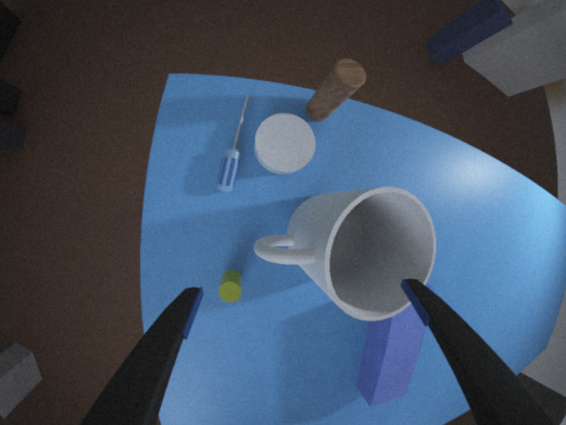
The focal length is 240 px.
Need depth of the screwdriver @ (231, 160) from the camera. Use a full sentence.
The z-distance from the camera to the screwdriver @ (231, 160) is 21.6 cm.
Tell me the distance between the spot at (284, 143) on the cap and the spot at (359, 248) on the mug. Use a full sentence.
From the spot at (284, 143) on the cap to the spot at (359, 248) on the mug it is 13.8 cm.
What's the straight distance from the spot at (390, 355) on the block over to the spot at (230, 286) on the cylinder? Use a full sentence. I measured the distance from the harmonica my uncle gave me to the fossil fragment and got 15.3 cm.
In the real scene, the spot at (390, 355) on the block and the spot at (230, 286) on the cylinder are separated by 19.7 cm, point to point.
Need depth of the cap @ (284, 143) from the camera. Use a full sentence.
The z-distance from the camera to the cap @ (284, 143) is 22 cm.
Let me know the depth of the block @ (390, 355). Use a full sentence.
Seen from the camera, the block @ (390, 355) lies at a depth of 21.9 cm.
